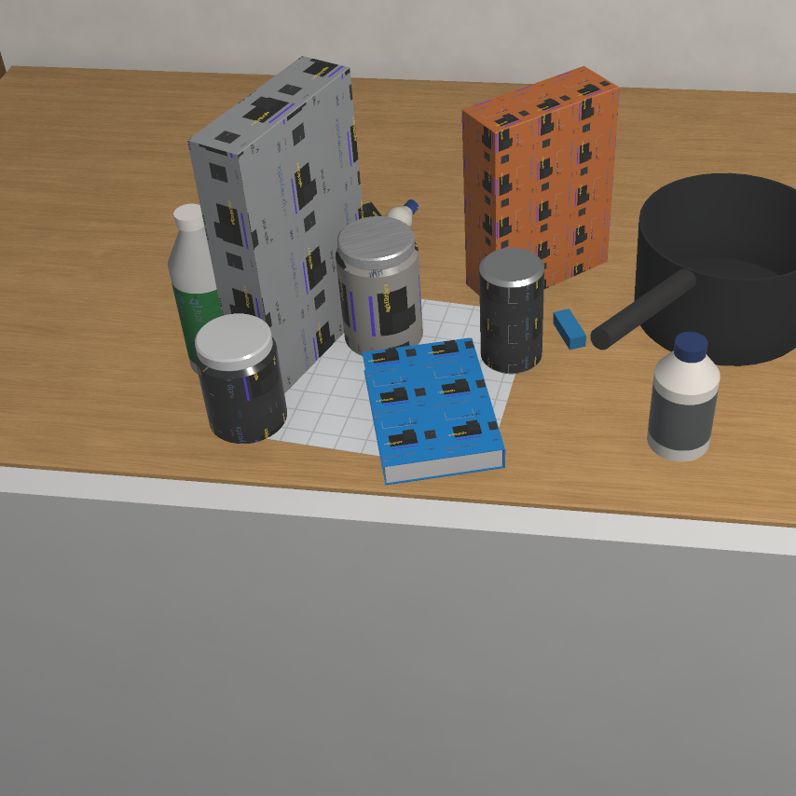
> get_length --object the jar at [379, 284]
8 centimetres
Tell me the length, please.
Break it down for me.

Real size = 8.0 cm (your figure)
So the length is 8.0 cm.
